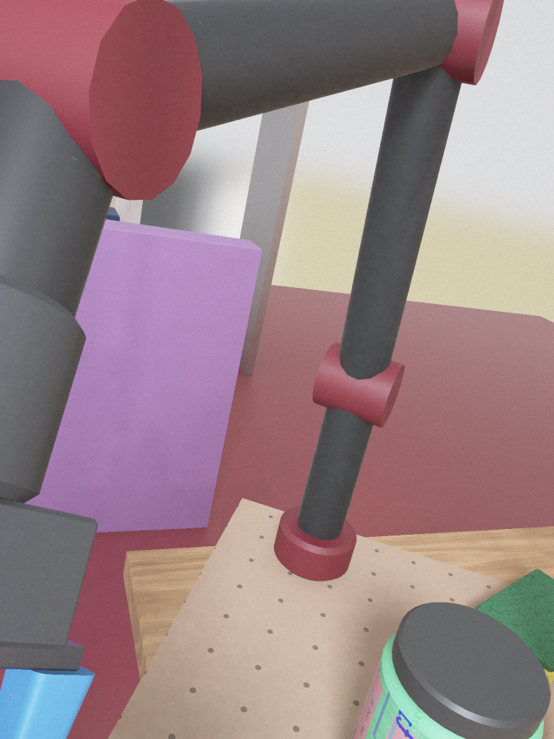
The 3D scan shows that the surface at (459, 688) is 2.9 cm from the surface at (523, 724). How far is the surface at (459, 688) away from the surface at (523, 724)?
2.9 cm.
